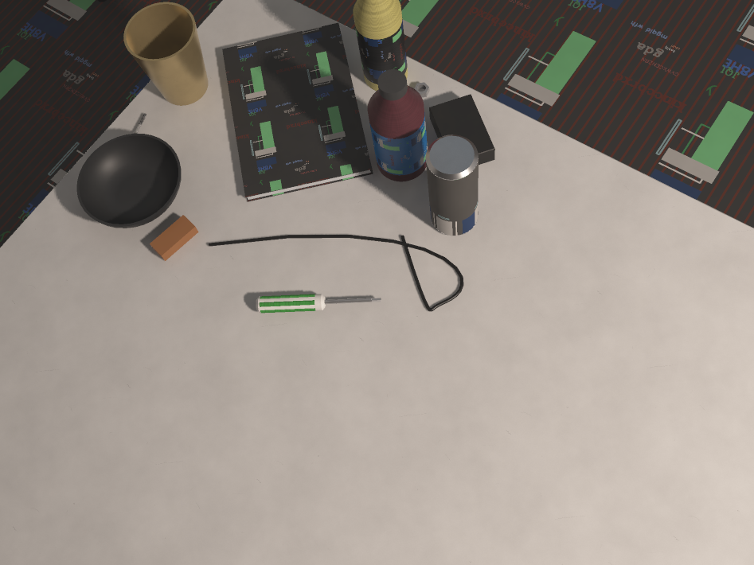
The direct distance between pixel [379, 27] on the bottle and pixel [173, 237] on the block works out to 33.2 cm.
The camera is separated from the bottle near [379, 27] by 104 cm.
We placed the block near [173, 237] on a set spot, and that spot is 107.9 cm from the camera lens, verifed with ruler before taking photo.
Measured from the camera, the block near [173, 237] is 107.9 cm away.
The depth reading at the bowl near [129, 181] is 113.3 cm.
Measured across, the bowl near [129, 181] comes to 12.1 cm.
